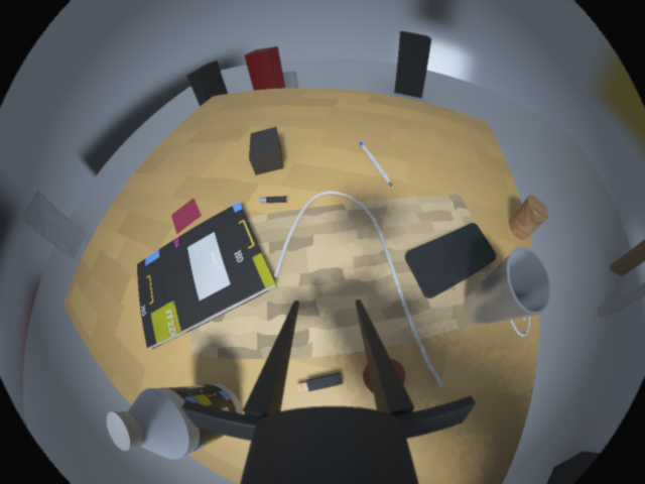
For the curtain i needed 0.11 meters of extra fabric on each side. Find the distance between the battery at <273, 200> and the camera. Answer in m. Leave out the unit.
0.327
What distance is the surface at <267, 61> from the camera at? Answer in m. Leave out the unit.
1.325
